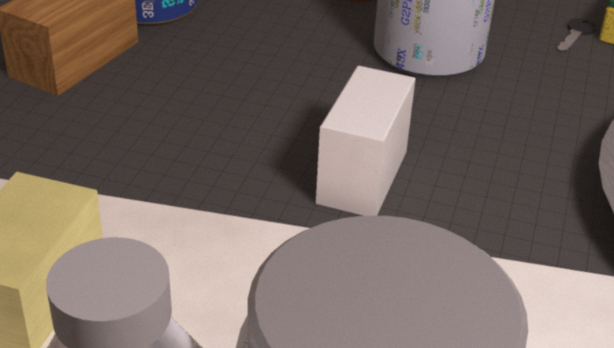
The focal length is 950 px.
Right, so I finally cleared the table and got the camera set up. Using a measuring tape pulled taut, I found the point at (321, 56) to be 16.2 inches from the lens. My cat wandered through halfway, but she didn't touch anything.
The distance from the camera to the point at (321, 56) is 16.2 inches.
